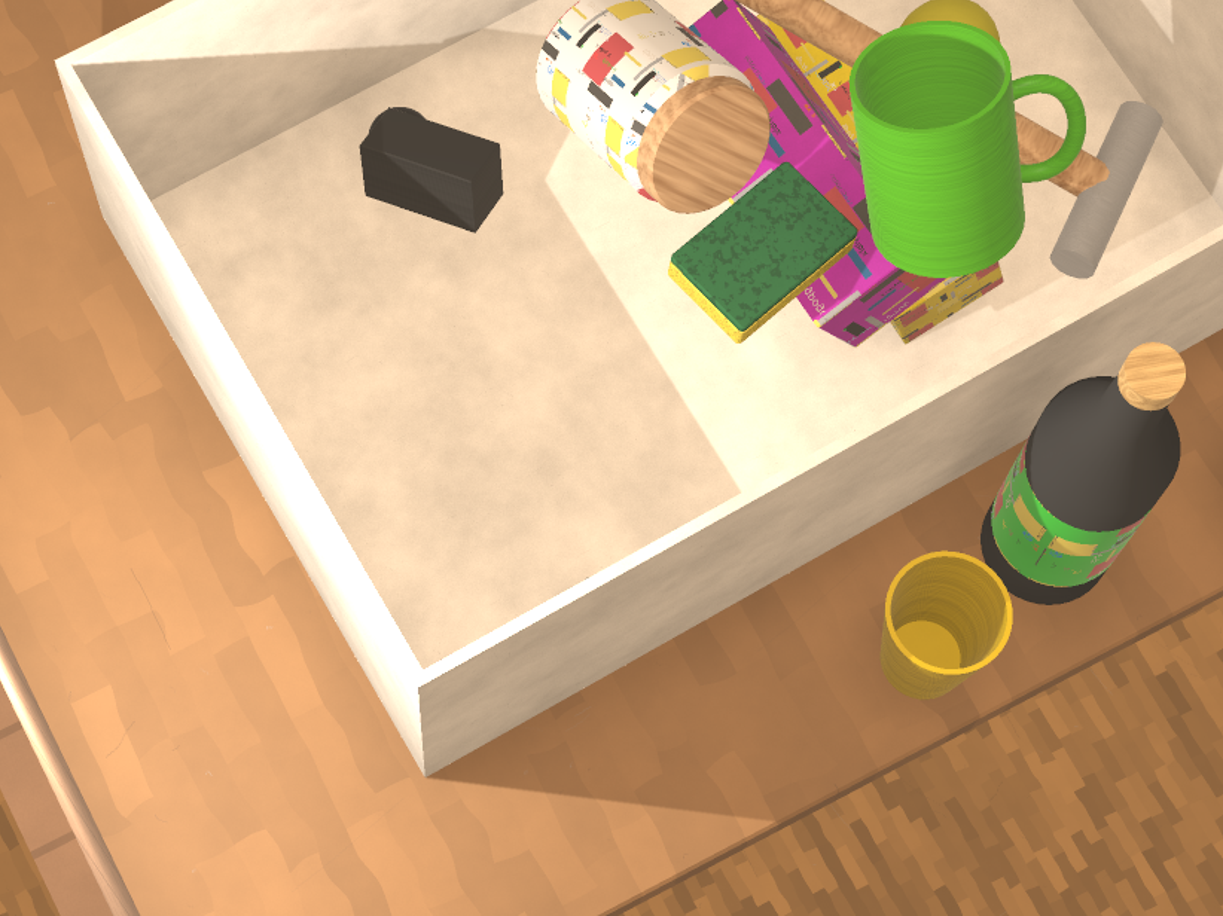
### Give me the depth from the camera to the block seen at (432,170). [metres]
1.73 m

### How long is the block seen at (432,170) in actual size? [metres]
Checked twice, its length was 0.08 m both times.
0.08 m

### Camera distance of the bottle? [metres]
1.42 m

